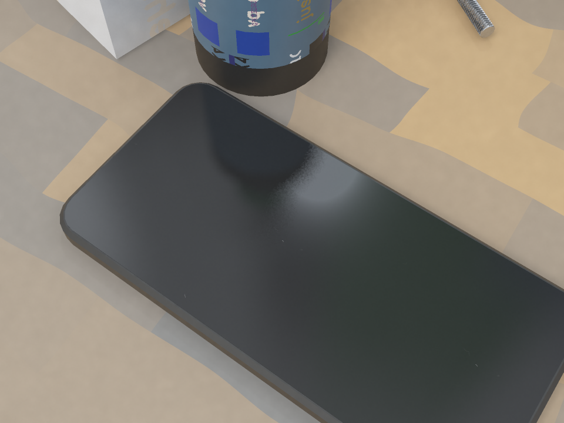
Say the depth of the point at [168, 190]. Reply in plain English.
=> The z-distance from the camera to the point at [168, 190] is 23 centimeters.
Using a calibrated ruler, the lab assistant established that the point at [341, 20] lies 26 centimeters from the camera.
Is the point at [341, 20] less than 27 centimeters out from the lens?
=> Yes
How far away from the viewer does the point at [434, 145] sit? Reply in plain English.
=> The depth of the point at [434, 145] is 23.3 centimeters.
